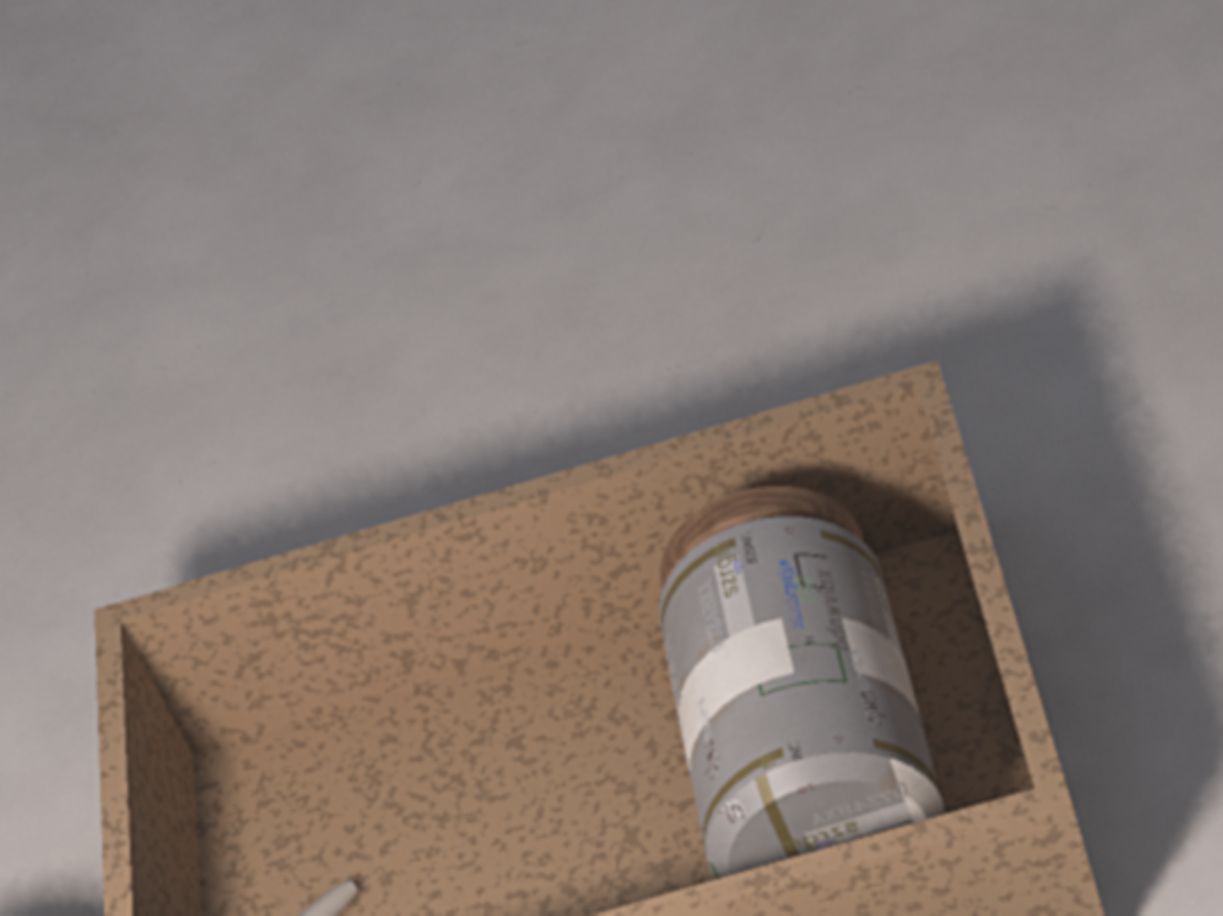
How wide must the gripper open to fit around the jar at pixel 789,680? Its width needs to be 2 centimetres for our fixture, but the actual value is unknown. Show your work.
Depth ≈ 115.2 cm
Edge pixels: (676, 699), (898, 640)
Apparent size = √((898 − 676)² + (699 − 640)²) = 230 px
Focal length ≈ 3600 px
Actual size = depth × apparent size / focal length = 115.2 × 230 / 3600 = 7.4 cm
